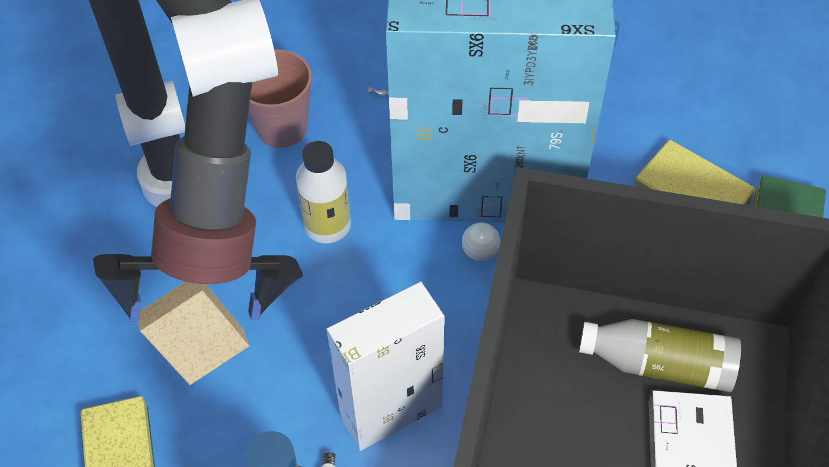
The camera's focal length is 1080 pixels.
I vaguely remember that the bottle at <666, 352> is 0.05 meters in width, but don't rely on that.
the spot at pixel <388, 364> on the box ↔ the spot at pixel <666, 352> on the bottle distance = 0.276 meters
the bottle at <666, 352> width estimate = 0.051 meters
